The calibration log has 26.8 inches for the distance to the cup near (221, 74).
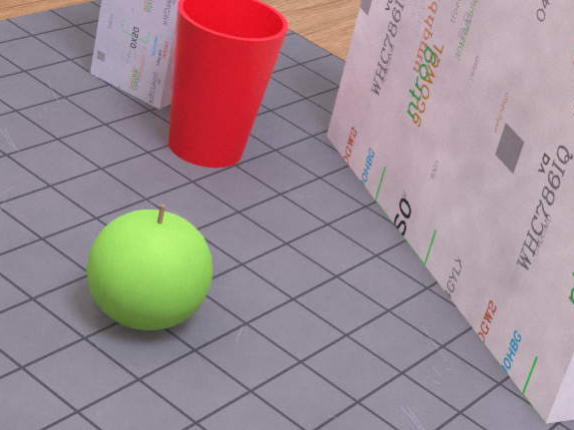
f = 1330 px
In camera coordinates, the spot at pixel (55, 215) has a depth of 25.6 inches.
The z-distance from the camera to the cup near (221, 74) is 26.8 inches.
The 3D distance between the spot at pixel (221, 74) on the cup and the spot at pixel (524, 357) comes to 8.3 inches.
